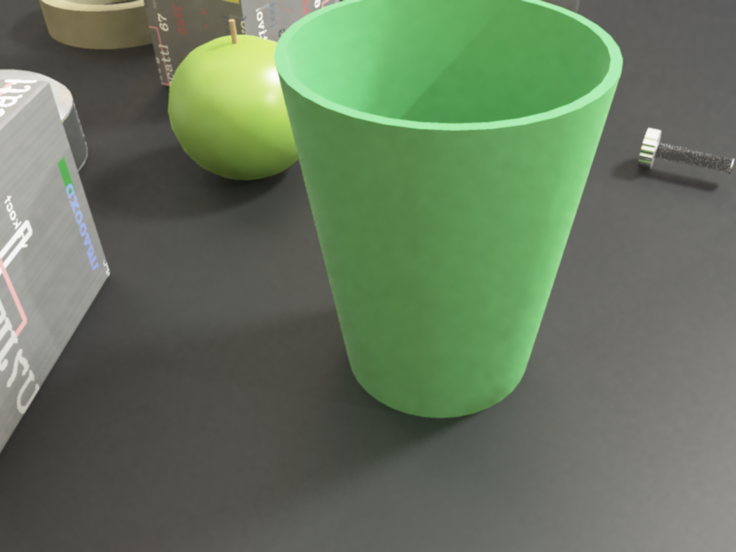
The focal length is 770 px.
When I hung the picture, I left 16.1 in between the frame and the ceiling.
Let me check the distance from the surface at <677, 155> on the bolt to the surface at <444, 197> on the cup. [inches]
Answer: 8.6
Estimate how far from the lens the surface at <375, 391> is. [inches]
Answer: 10
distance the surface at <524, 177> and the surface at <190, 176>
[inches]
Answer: 9
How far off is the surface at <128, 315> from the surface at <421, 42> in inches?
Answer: 5.9
